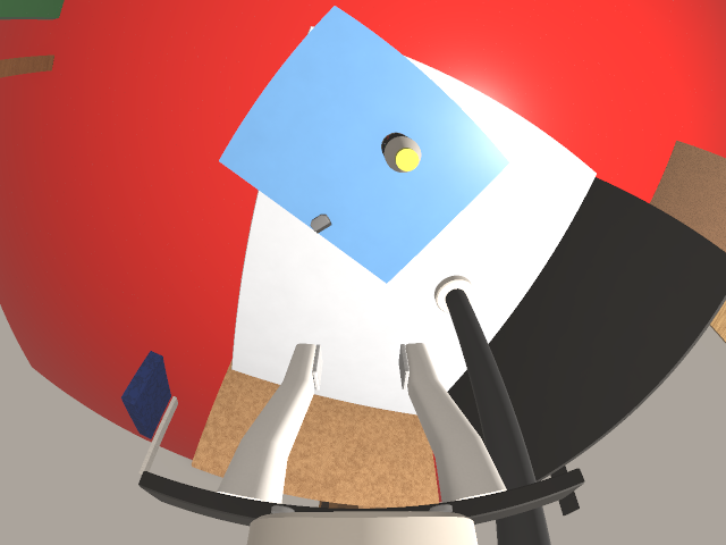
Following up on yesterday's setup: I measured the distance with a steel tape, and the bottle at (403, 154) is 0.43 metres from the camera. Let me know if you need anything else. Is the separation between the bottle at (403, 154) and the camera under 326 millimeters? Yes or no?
no
